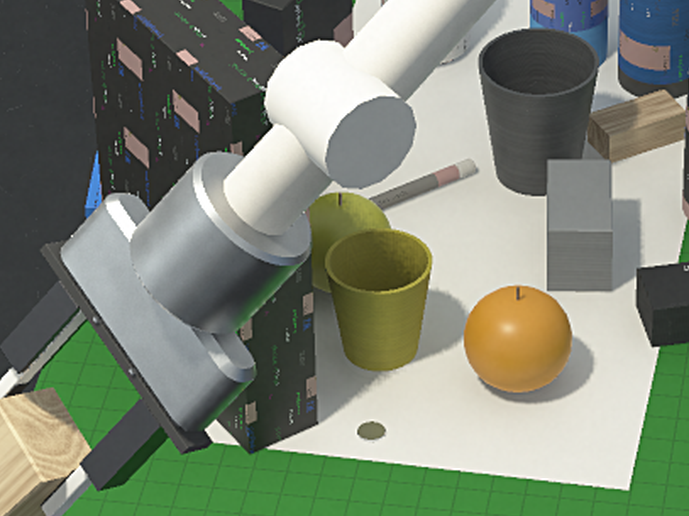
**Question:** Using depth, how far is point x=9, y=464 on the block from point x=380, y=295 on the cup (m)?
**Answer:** 0.59

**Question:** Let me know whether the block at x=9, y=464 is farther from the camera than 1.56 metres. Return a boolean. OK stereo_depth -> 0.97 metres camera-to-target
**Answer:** False

